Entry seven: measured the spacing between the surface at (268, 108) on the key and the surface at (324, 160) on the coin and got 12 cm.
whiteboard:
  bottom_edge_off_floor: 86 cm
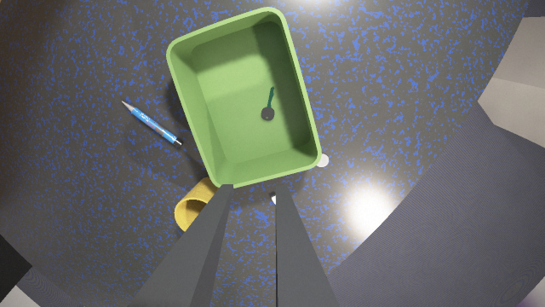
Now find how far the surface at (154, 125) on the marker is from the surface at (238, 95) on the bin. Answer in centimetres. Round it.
Straight line: 14 cm.

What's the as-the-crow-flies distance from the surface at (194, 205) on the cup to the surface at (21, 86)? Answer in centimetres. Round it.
48 cm

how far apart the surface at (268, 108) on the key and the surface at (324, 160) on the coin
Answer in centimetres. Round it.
Straight line: 12 cm.

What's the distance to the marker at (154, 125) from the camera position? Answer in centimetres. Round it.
That's 39 cm.

